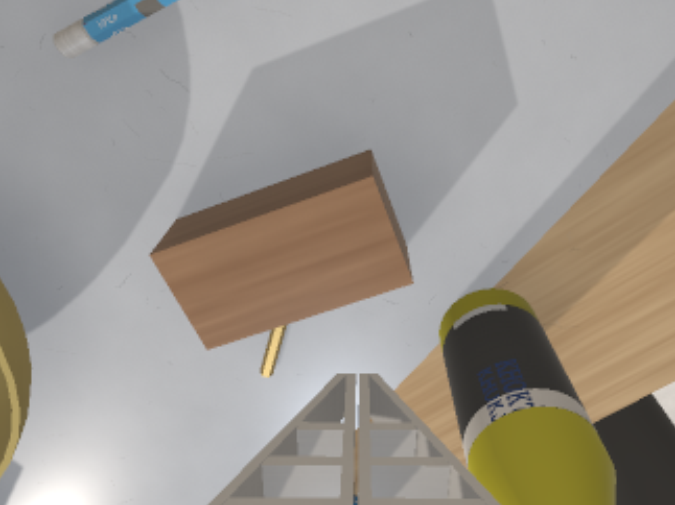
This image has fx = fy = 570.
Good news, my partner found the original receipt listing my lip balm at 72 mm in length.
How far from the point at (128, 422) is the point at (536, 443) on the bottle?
Going straight from the point at (536, 443) on the bottle to the point at (128, 422) covers 225 mm.
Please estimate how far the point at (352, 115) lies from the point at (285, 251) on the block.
Straight-line distance, the point at (285, 251) on the block to the point at (352, 115): 64 mm.
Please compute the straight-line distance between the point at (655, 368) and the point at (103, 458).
Measured in 3D, the distance from the point at (655, 368) to the point at (103, 458) is 307 mm.
